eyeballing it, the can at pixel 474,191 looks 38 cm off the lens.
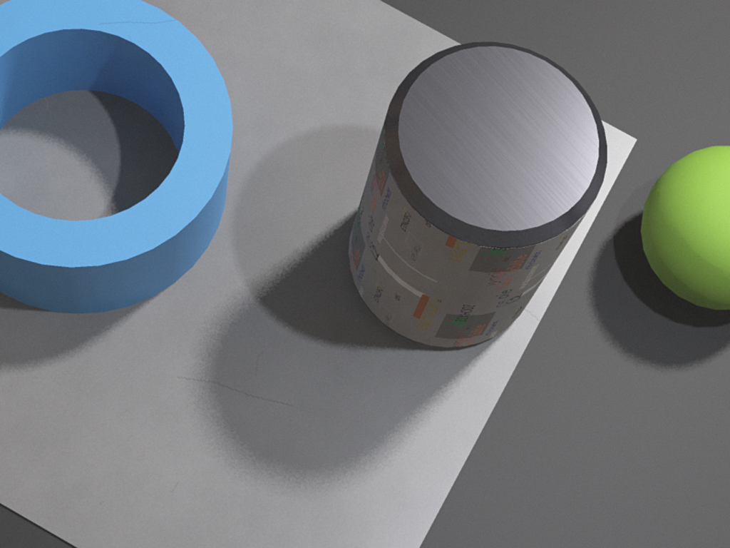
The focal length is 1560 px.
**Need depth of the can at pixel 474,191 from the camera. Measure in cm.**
It's about 49.5 cm away.

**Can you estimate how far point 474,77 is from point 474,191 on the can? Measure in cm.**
I get 4.1 cm.

